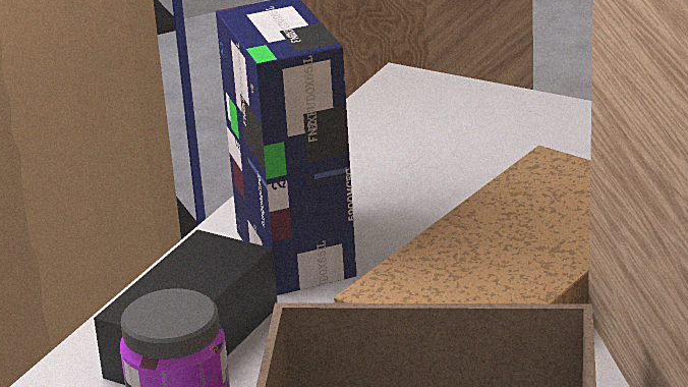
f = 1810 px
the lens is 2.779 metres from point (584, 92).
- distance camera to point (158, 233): 1.602 metres
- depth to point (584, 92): 2.779 metres
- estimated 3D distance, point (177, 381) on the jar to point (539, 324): 0.201 metres
